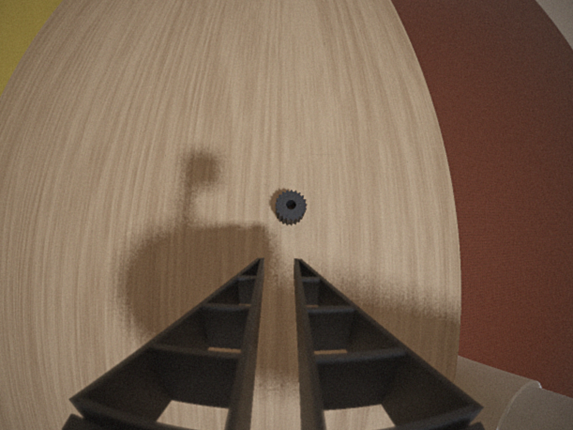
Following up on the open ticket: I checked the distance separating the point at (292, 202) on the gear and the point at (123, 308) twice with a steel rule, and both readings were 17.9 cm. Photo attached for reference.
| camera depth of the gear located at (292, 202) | 21.3 cm |
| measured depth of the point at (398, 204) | 23.3 cm |
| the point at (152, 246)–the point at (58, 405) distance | 23.5 cm |
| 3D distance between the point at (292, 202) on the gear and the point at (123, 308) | 17.9 cm |
